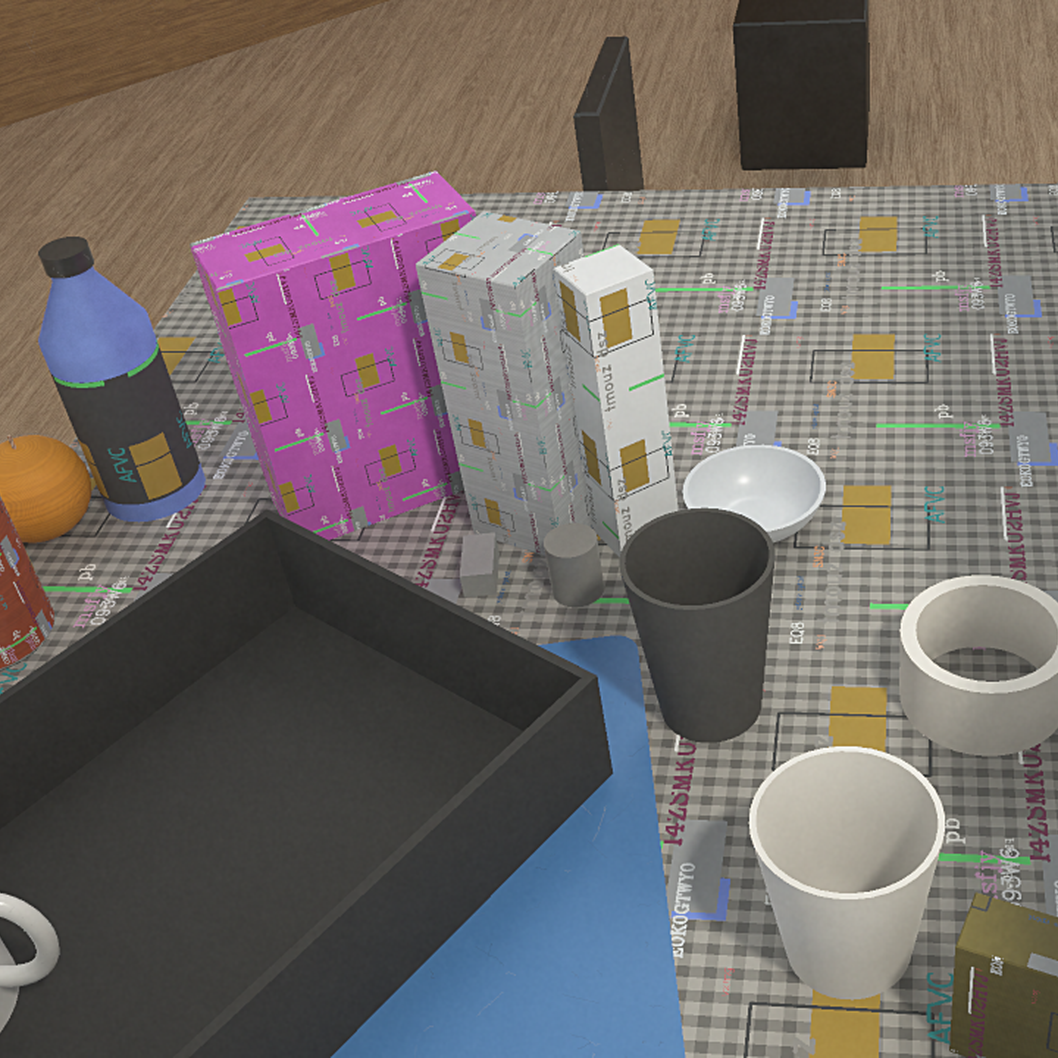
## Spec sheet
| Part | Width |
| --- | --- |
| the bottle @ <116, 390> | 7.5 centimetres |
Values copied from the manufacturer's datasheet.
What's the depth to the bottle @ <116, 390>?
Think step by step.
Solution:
True size ≈ 7.5 cm (from the question)
Edges: (62, 398), (163, 357)
Size in pixels = √((163 − 62)² + (398 − 357)²) = 109 px
Focal length ≈ 1510 px
Depth = focal length × true size ÷ size in pixels = 1510 × 7.5 ÷ 109 = 103.9 cm
